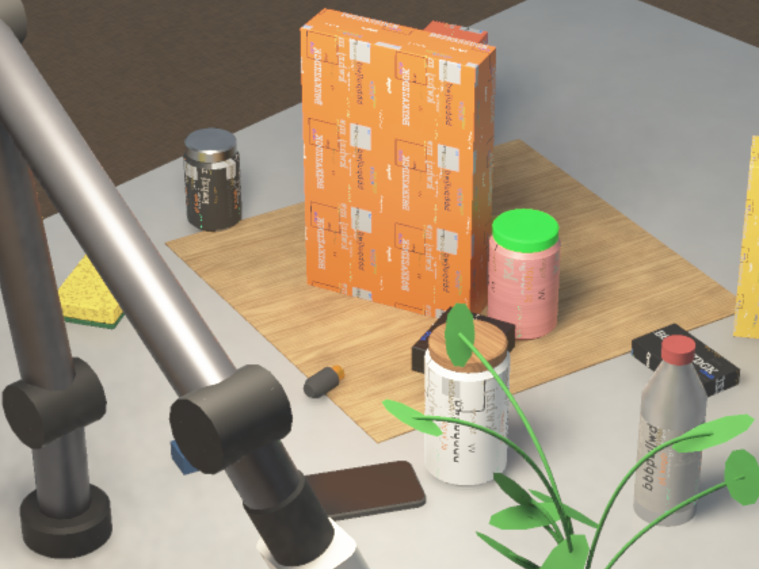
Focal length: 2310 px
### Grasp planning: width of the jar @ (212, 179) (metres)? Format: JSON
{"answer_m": 0.06}

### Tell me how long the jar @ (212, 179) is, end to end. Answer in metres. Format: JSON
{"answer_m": 0.11}

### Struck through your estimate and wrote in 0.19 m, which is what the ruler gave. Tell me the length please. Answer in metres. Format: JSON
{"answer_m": 0.19}

